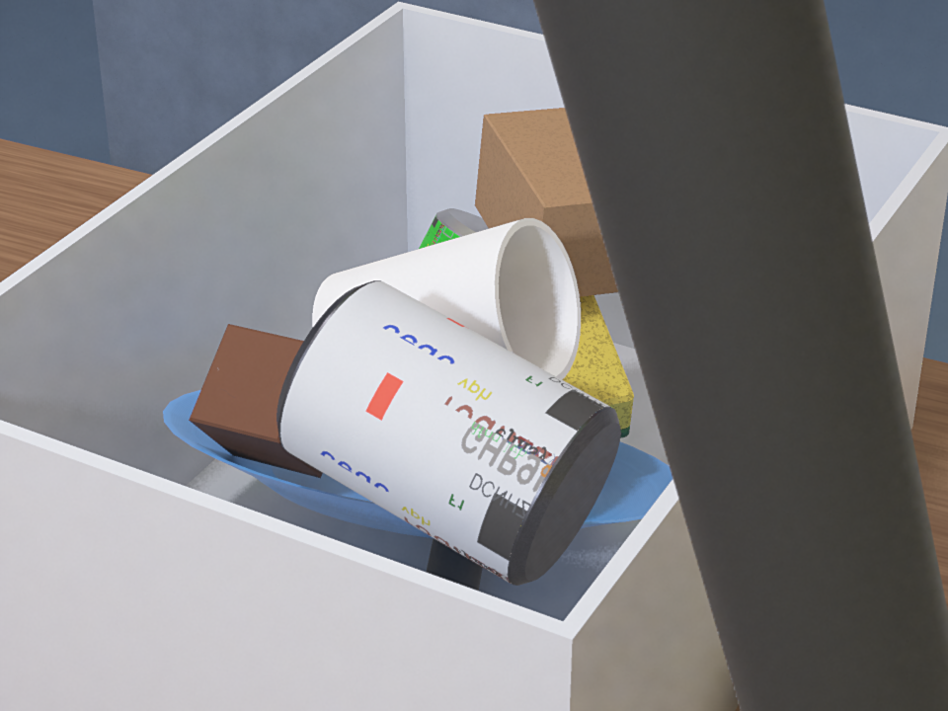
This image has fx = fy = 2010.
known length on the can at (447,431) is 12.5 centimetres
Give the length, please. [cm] 12.5 centimetres
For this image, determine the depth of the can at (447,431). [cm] 70.9 centimetres
